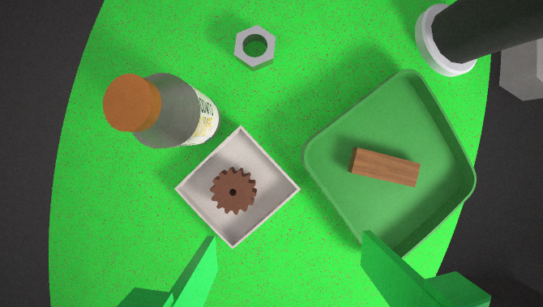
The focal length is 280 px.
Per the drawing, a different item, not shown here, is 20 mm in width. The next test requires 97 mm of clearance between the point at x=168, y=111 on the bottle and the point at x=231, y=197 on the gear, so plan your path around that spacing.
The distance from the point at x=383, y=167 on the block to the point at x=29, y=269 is 1803 mm.
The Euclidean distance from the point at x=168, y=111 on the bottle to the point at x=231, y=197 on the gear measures 127 mm.
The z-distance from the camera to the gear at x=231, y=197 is 257 mm.
